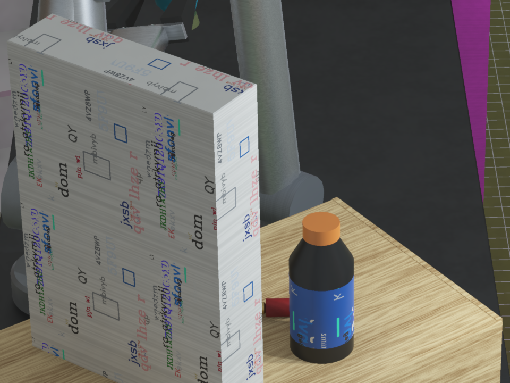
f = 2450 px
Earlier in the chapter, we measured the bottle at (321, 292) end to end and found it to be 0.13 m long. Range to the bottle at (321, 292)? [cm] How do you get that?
Real size = 13.0 cm (from the question)
Opposite edges: (321, 211), (321, 363)
Size in the image = 363 - 211 = 152 px
Distance = focal length * real size / size in the image = 2450 * 13.0 / 152 = 209.5 cm
